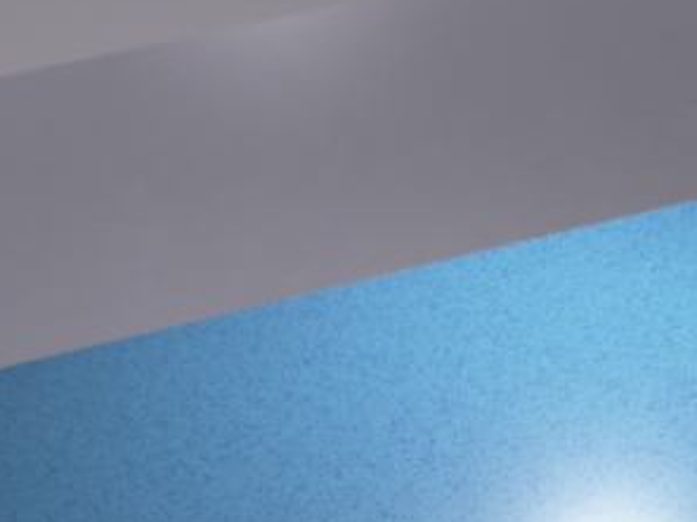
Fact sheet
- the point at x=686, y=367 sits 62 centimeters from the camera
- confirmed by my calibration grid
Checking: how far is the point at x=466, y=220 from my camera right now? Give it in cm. 228.5 centimeters.
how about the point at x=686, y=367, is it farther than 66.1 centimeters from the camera No
